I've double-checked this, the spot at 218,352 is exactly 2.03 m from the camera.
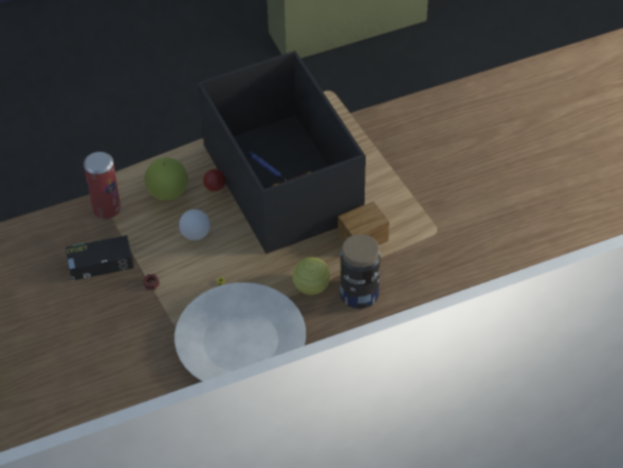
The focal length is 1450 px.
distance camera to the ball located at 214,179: 2.2 m
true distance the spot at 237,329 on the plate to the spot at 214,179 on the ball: 0.26 m
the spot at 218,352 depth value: 2.03 m
